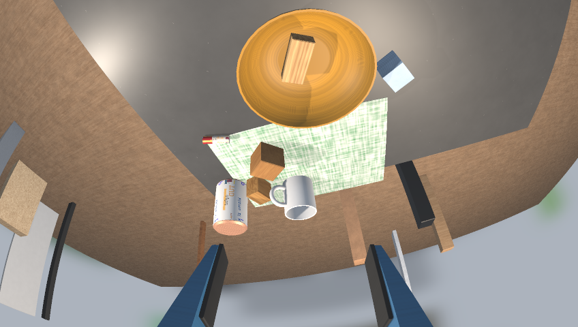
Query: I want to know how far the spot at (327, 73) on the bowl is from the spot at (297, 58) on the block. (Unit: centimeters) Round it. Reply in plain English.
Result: The direct distance between the spot at (327, 73) on the bowl and the spot at (297, 58) on the block works out to 7 cm.
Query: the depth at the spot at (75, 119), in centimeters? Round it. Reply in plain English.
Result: The camera sees the spot at (75, 119) at a depth of 130 cm.
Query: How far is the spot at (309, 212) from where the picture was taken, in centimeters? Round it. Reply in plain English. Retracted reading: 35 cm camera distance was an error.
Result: The spot at (309, 212) is at a depth of 58 cm.
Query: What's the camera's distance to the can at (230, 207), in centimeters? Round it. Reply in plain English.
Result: The camera sees the can at (230, 207) at a depth of 52 cm.
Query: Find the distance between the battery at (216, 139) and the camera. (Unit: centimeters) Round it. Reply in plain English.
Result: The camera sees the battery at (216, 139) at a depth of 45 cm.
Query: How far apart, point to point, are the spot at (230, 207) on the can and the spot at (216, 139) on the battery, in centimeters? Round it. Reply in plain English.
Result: Between the spot at (230, 207) on the can and the spot at (216, 139) on the battery, the distance is 15 cm.
